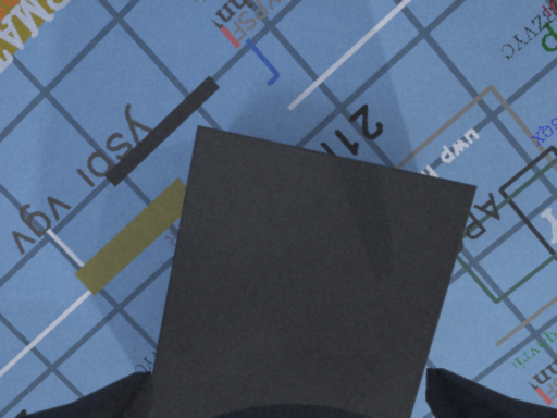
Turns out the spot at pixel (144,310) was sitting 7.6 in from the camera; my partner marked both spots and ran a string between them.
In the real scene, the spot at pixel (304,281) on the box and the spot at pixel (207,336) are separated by 1.4 in, point to point.
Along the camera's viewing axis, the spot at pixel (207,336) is 5.2 in out.
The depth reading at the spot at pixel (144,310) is 7.6 in.
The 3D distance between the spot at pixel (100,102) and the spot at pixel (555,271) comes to 8.2 in.
